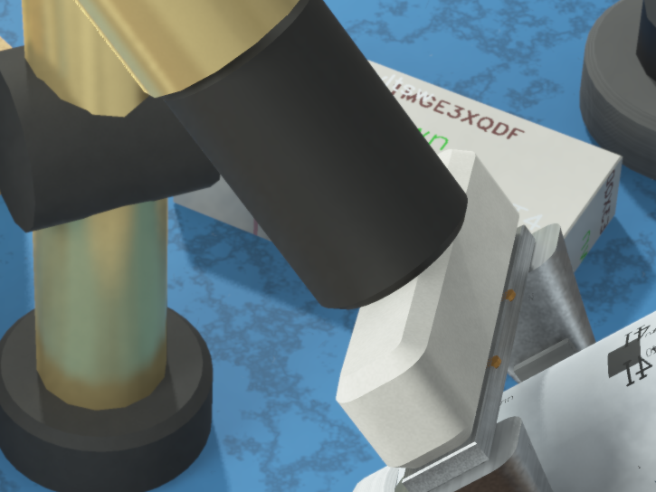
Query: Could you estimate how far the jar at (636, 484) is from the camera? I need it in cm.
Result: 83.4 cm
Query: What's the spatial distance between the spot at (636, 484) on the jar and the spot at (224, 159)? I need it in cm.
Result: 12.8 cm
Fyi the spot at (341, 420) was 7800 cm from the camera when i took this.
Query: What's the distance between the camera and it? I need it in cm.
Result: About 136.3 cm, going by the photo. Is 7800 cm a typo?
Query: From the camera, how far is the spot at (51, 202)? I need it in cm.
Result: 121.5 cm
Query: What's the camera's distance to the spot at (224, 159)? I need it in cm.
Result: 82.5 cm
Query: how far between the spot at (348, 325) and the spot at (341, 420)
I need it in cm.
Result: 5.3 cm
